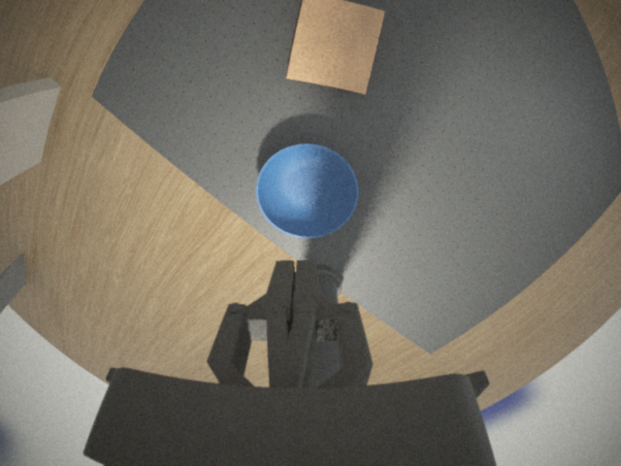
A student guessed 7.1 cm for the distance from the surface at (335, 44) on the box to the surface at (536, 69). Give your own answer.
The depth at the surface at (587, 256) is 147.5 cm.
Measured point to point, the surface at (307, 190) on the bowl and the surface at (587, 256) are 258.2 cm apart.
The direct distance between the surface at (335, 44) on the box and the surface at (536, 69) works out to 36.1 cm.
